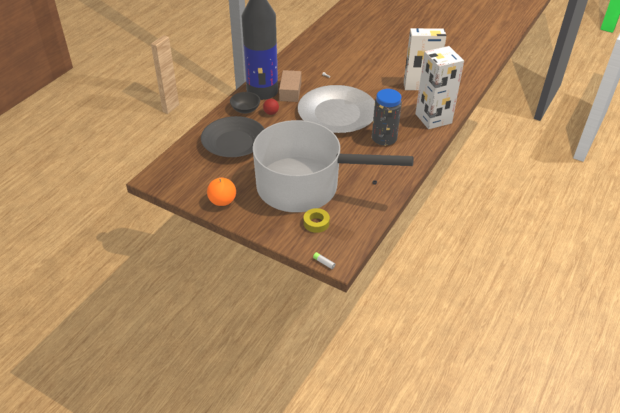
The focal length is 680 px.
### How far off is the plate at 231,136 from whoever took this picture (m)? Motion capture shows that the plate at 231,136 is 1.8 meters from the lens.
1.8 meters.

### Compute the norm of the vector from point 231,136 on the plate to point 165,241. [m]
1 meter.

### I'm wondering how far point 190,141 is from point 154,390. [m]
0.9 meters.

